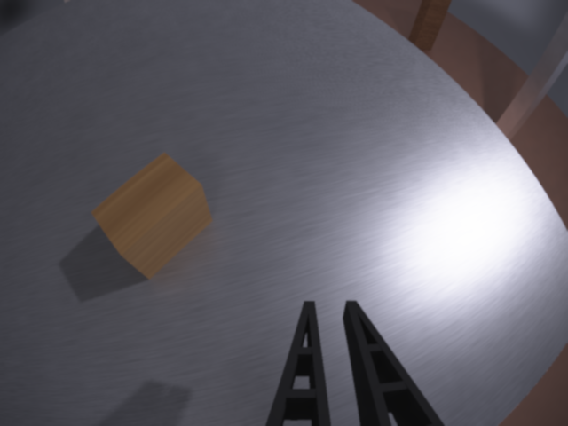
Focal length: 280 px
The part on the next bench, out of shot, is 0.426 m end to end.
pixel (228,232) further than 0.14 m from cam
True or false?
True

